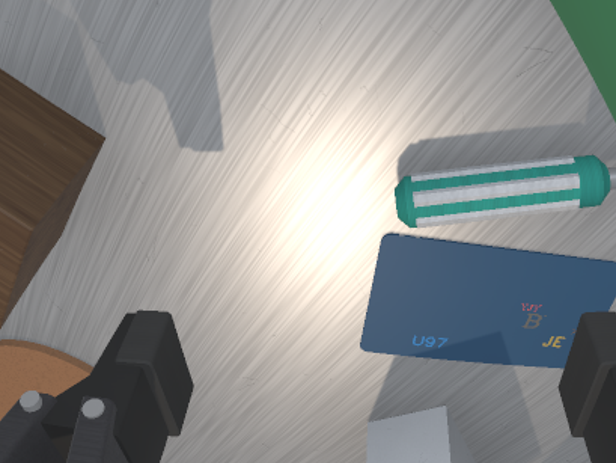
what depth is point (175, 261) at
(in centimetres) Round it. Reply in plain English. Measured from the camera, point (175, 261) is 19 centimeters away.
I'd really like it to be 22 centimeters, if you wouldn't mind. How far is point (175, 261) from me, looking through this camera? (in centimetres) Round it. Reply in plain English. Along the camera's viewing axis, point (175, 261) is 19 centimeters out.
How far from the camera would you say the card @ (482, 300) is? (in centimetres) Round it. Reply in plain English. The card @ (482, 300) has a depth from the camera of 18 centimeters.
